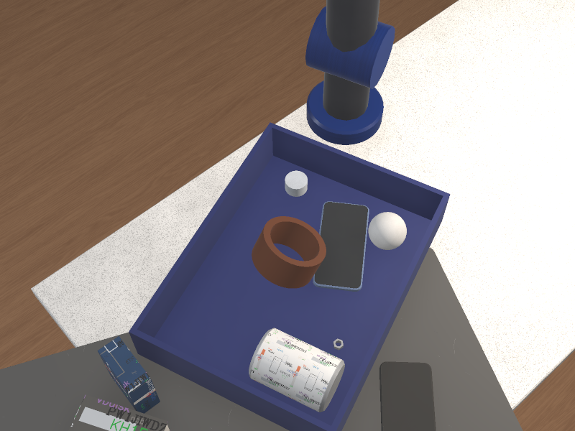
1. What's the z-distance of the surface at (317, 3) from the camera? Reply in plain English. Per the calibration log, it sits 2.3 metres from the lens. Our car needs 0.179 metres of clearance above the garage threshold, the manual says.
The surface at (317, 3) is at a depth of 2.3 metres.
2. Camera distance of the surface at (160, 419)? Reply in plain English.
Relative to the camera, the surface at (160, 419) sits at a depth of 0.812 metres.
